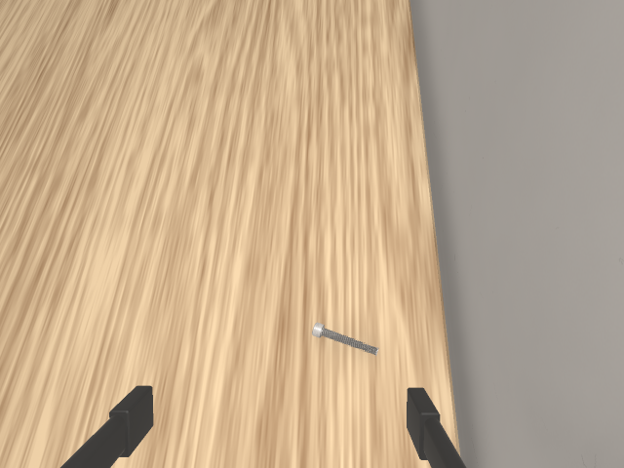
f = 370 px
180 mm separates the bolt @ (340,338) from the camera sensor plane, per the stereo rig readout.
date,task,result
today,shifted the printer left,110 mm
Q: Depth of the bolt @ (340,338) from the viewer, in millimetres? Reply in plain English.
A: The bolt @ (340,338) is at a depth of 180 mm.
